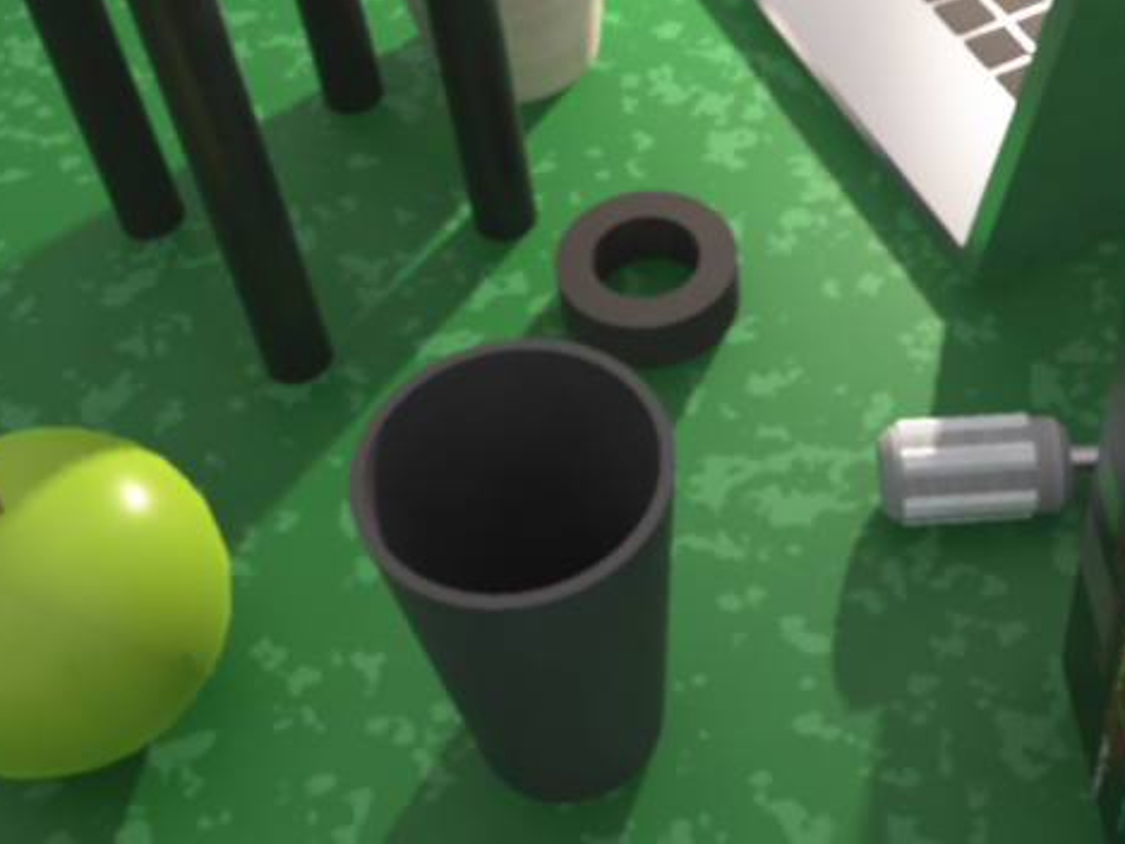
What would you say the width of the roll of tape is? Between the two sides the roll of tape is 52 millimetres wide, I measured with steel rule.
52 millimetres
